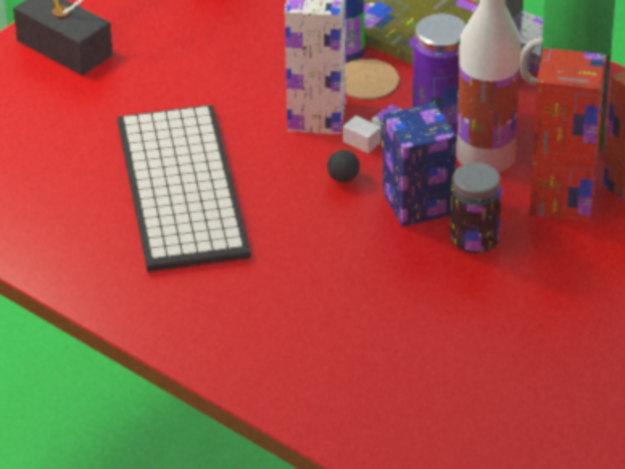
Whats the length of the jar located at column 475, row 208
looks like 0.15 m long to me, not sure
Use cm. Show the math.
Depth ≈ 296.1 cm
Edges: (475, 163), (475, 252)
Apparent size = 252 - 163 = 89 px
Focal length ≈ 2420 px
Real size = depth · apparent size / focal length = 296.1 · 89 / 2420 = 10.9 cm
